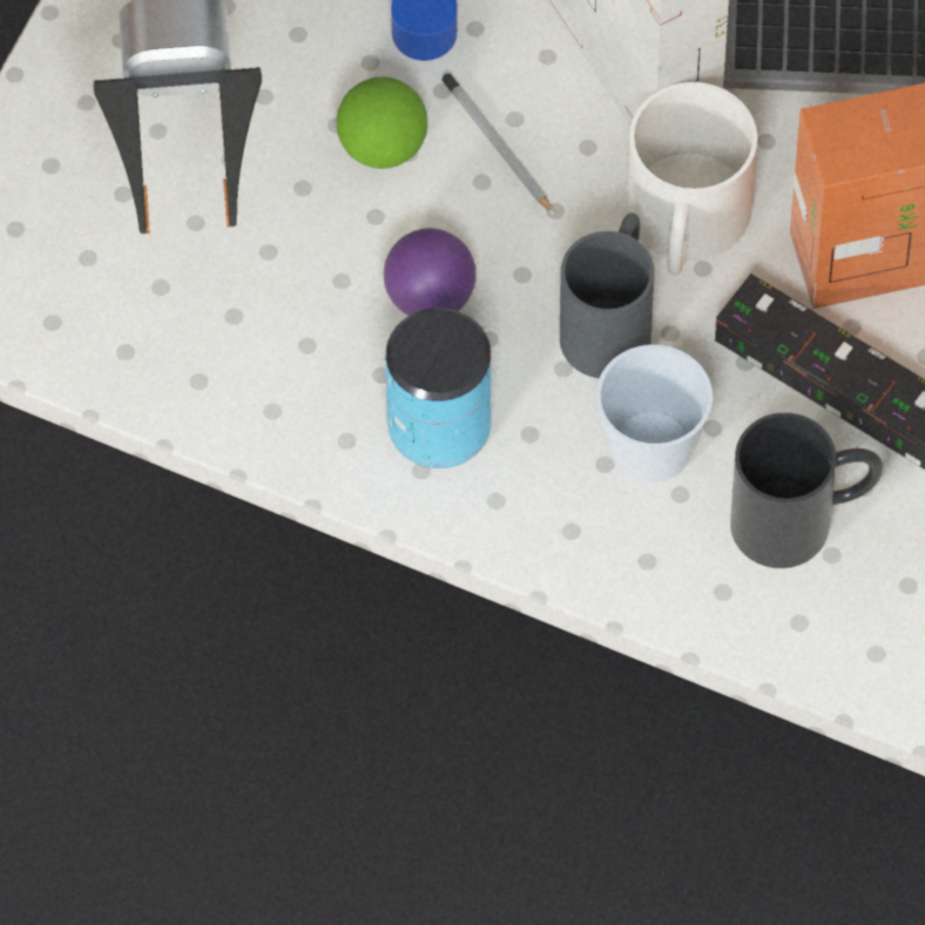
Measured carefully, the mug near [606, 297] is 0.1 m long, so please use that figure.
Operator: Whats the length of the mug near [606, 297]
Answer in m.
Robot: 0.1 m
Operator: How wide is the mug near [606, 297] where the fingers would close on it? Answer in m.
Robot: Approx. 0.07 m
